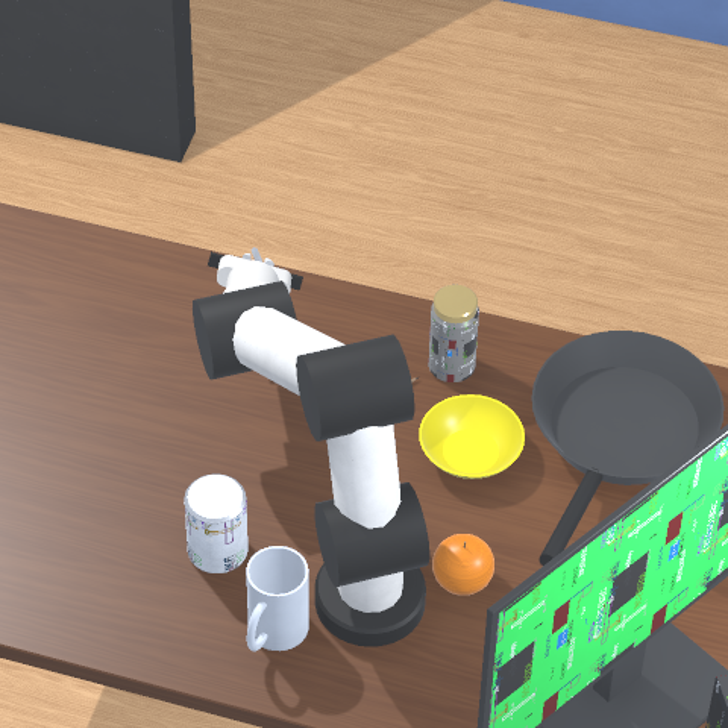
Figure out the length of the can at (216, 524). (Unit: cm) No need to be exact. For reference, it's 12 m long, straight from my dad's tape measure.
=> It looks closer to 12 cm, so I'd double-check that 12 m.
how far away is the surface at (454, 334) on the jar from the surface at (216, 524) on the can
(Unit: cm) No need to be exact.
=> 42 cm.
